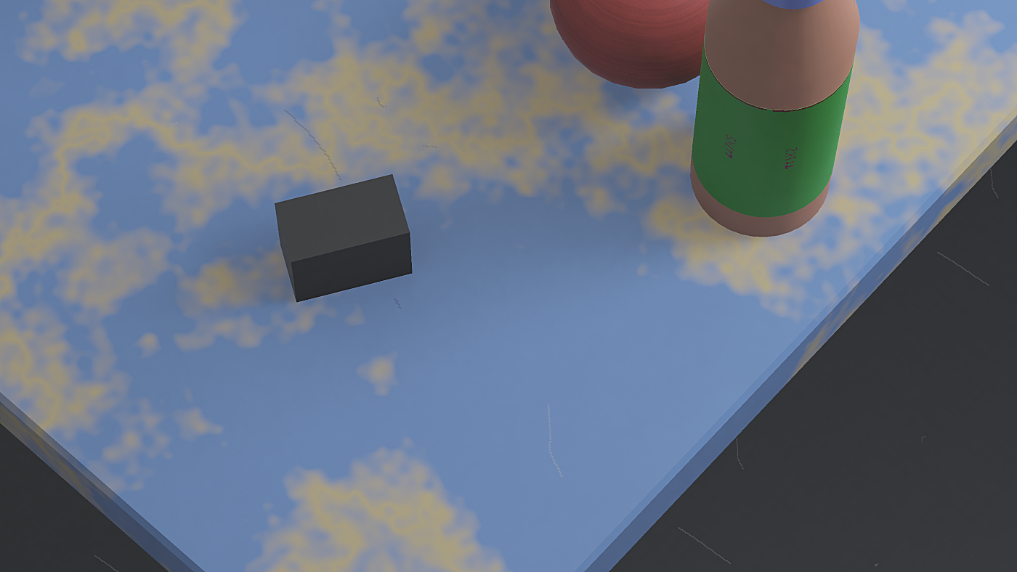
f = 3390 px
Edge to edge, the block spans 4.1 cm.
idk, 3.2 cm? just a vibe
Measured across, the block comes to 4.1 cm.
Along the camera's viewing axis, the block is 109.3 cm out.
